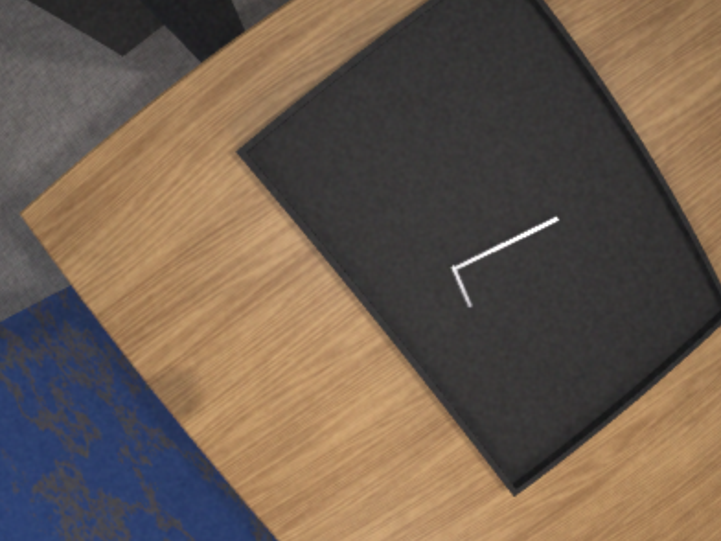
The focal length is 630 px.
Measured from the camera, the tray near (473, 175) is 33 cm away.
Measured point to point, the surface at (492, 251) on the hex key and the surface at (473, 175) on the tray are 4 cm apart.
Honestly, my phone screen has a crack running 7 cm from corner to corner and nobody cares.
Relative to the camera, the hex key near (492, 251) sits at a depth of 34 cm.
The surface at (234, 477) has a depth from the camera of 35 cm.
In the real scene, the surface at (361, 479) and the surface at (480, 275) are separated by 14 cm, point to point.
